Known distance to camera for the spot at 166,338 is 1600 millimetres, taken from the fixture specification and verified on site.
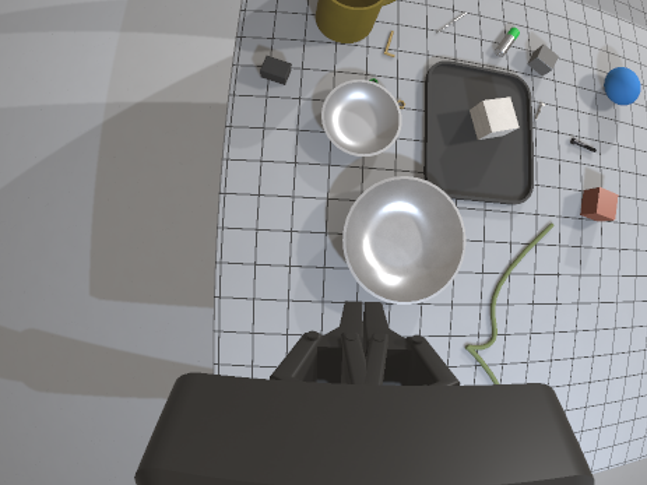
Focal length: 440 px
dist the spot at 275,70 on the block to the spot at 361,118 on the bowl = 139 millimetres
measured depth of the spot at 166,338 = 1600 millimetres
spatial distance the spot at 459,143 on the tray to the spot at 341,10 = 259 millimetres
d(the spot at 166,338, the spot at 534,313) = 1377 millimetres
